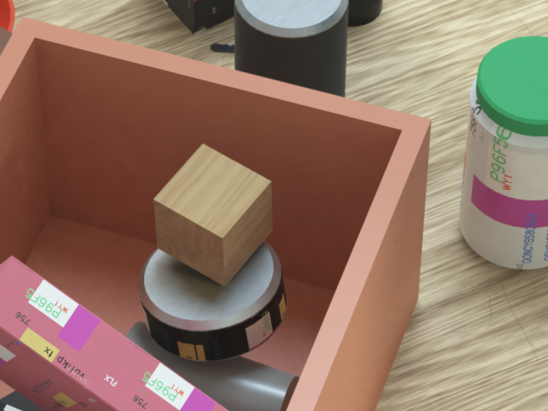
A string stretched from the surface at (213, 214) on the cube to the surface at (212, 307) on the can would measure 6 cm.
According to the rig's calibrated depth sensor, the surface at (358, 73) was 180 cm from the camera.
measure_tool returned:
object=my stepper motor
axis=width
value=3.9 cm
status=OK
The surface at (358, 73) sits 180 cm from the camera.
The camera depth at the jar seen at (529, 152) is 160 cm.
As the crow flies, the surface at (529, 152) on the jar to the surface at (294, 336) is 18 cm.
